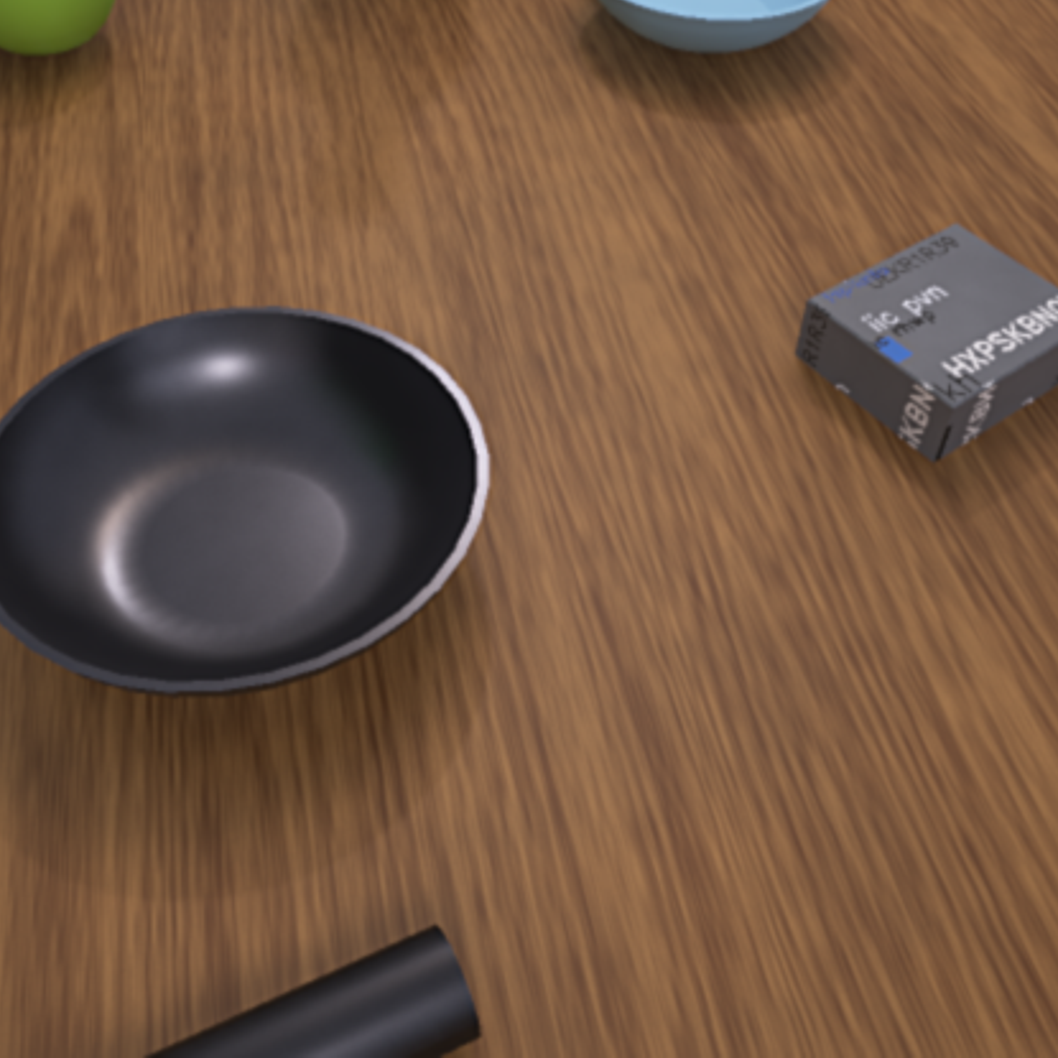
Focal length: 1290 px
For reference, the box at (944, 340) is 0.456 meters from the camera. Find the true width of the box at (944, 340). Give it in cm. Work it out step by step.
Depth = 45.6 cm (as stated)
Opposite edges: (866, 271), (1031, 399)
Size in the image = √((1031 - 866)² + (399 - 271)²) = 209 px
Actual size = depth · size in the image / focal length = 45.6 · 209 / 1290 = 7.4 cm
